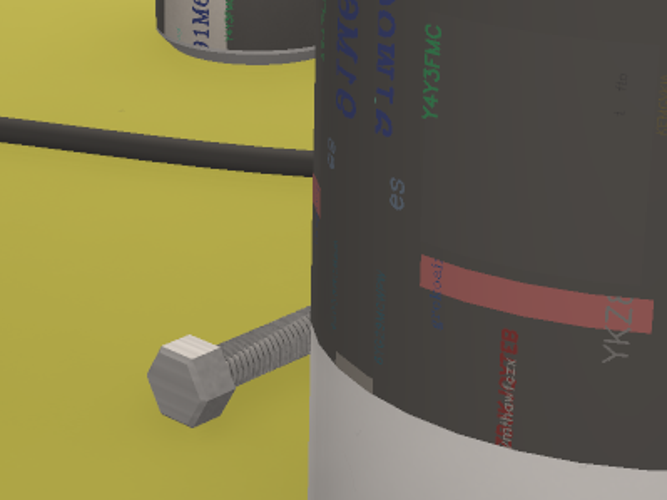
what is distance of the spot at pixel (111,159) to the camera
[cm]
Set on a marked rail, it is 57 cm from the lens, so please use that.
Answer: 57 cm.
